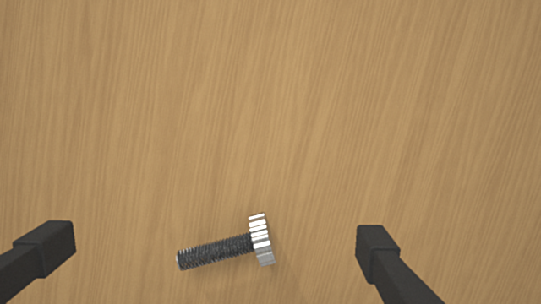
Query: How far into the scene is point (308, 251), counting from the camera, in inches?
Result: 7.8
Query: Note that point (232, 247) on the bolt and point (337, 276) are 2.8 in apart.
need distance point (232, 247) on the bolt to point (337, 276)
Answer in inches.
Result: 2.8
